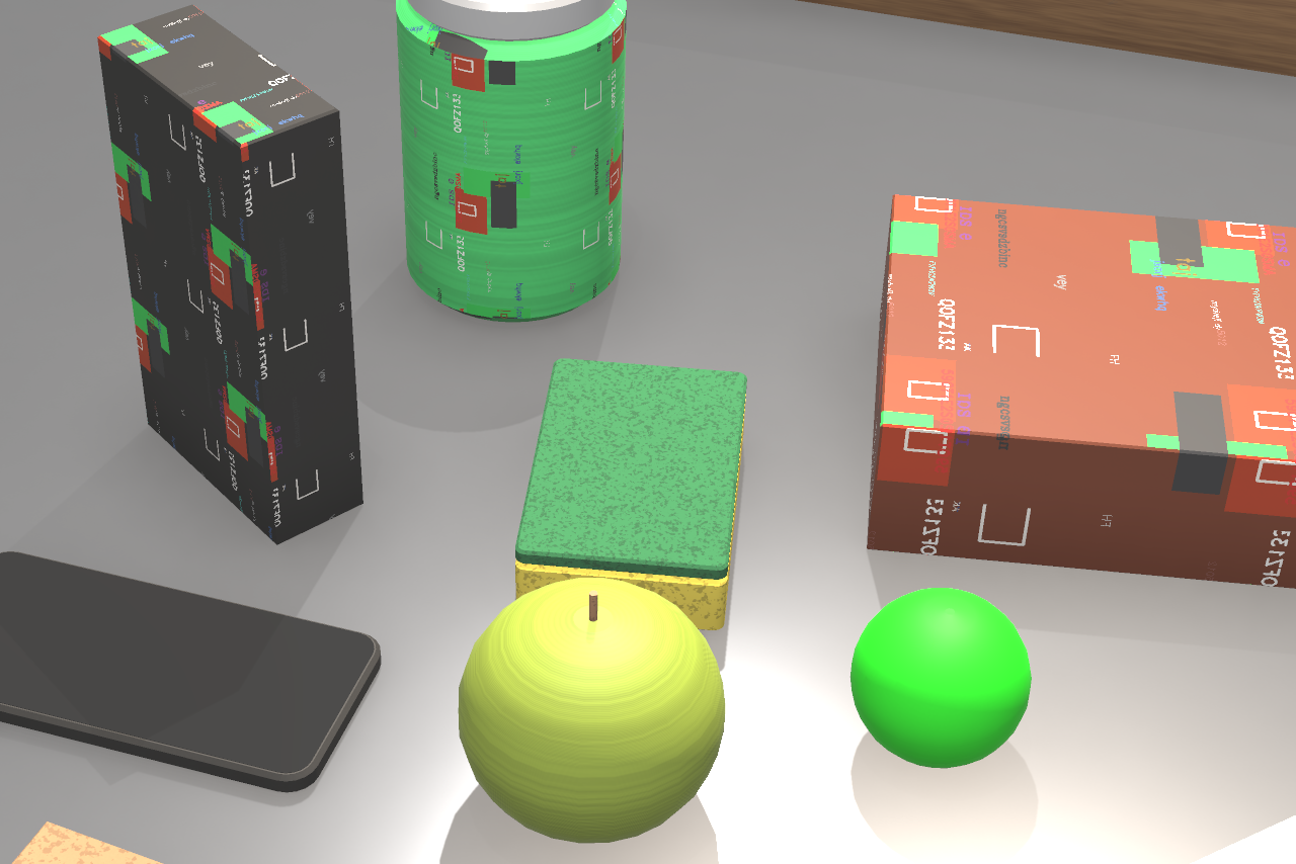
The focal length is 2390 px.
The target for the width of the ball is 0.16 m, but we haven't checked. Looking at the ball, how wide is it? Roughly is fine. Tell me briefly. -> Measured across, the ball comes to 0.06 m.
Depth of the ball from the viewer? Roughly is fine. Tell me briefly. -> The depth of the ball is 0.73 m.
